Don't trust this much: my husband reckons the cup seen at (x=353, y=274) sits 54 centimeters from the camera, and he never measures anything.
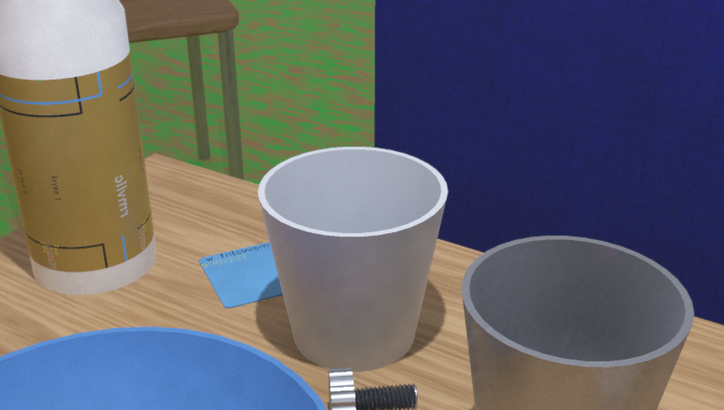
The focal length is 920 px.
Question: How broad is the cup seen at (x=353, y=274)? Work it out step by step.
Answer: Depth ≈ 42.6 cm
Opposite edges: (269, 238), (427, 275)
Size in the image = √((427 − 269)² + (275 − 238)²) = 162 px
Physical size = depth × size in the image ÷ focal length = 42.6 × 162 ÷ 920 = 7.5 cm
